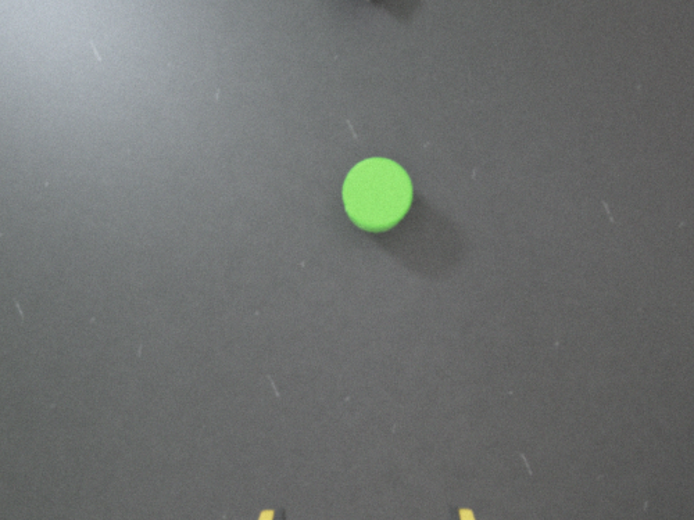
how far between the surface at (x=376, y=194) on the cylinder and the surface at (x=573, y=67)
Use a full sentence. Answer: Taking depth into account, the surface at (x=376, y=194) on the cylinder and the surface at (x=573, y=67) are 15 centimetres apart.
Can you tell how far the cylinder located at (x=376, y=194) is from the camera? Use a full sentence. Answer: The distance from the camera to the cylinder located at (x=376, y=194) is 33.5 centimetres.
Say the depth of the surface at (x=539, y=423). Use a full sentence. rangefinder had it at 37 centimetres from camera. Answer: The range from the camera to the surface at (x=539, y=423) is 37 centimetres.
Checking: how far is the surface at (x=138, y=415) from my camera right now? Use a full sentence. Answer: In camera coordinates, the surface at (x=138, y=415) has a depth of 37.5 centimetres.
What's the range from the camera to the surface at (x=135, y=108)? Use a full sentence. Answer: The distance between the lens and the surface at (x=135, y=108) is 37.8 centimetres.
